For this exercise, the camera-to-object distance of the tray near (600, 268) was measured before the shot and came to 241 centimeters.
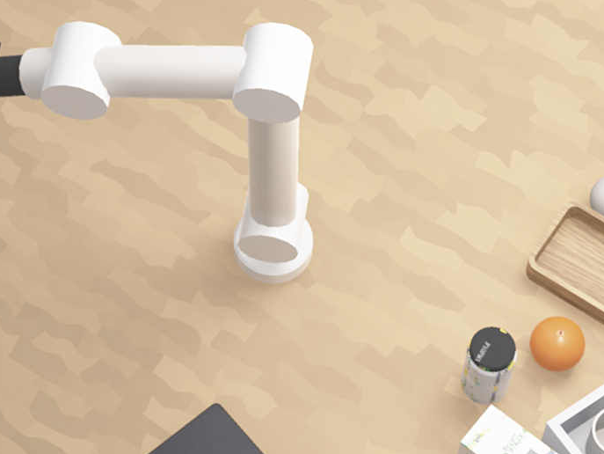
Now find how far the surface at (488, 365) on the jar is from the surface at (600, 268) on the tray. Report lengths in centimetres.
Roughly 23 centimeters
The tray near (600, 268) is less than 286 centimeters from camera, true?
Yes
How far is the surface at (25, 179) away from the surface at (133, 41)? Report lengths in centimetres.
Roughly 22 centimeters
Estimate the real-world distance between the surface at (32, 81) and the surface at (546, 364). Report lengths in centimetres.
Roughly 64 centimeters
